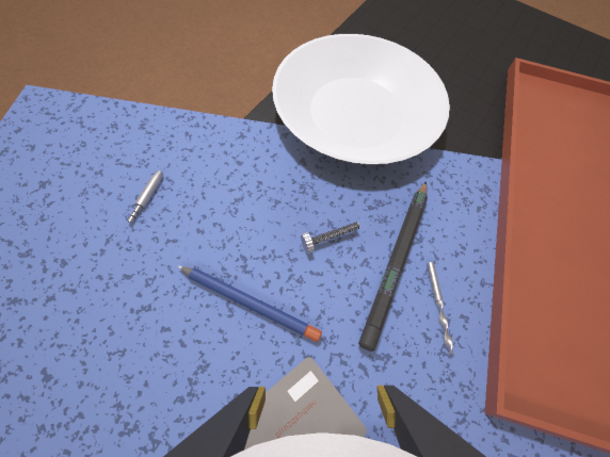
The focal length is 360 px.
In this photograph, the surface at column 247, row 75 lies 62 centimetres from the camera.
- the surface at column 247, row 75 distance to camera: 62 centimetres
